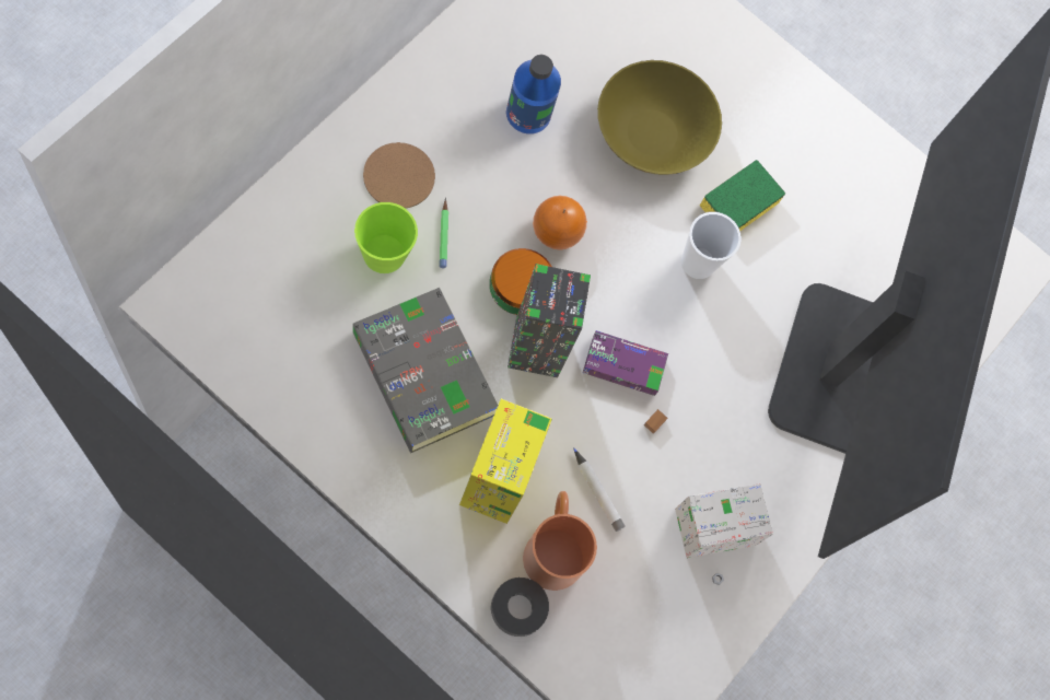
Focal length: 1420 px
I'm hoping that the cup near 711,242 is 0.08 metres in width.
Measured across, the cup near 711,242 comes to 0.09 metres.
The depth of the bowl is 2 metres.
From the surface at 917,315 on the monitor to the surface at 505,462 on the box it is 0.51 metres.
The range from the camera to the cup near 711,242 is 1.92 metres.
